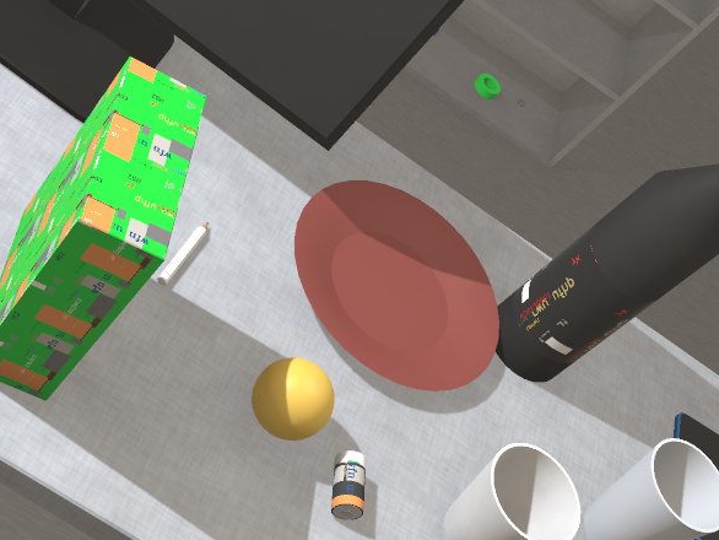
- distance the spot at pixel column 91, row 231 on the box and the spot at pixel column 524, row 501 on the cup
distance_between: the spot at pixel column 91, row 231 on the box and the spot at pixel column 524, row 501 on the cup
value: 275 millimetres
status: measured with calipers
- 275 millimetres
